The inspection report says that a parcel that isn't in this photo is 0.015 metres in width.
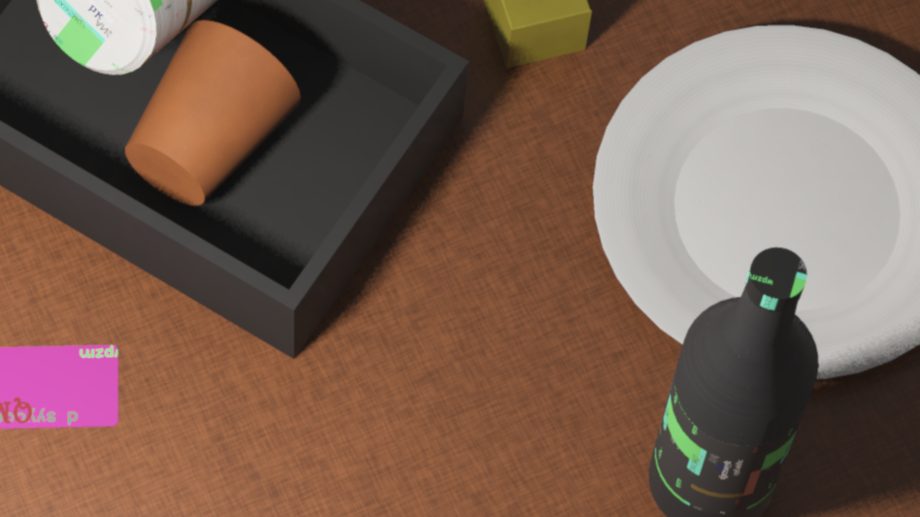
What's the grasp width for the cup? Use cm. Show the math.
Depth ≈ 202.4 cm
Endpoints: (164, 74), (248, 155)
Size in pixels = √((248 - 164)² + (155 - 74)²) = 117 px
Focal length ≈ 3270 px
True size = depth × size in pixels / focal length = 202.4 × 117 / 3270 = 7.2 cm
